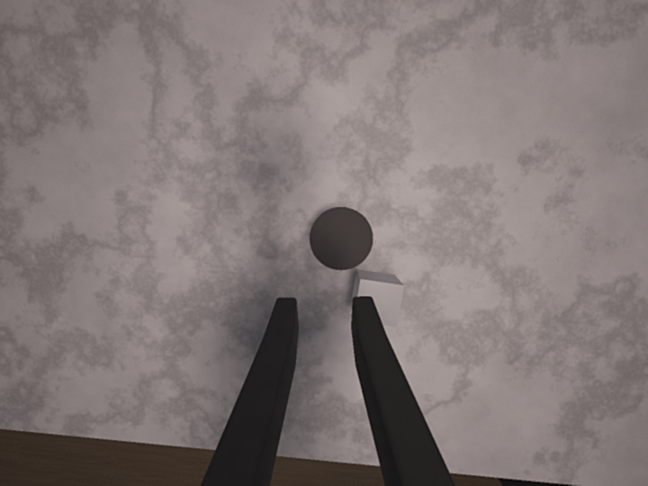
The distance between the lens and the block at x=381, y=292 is 0.206 m.
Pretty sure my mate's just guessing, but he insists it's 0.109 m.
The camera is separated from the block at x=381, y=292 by 0.206 m.
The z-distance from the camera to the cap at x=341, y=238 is 0.216 m.
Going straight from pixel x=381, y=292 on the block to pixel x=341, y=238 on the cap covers 0.049 m.
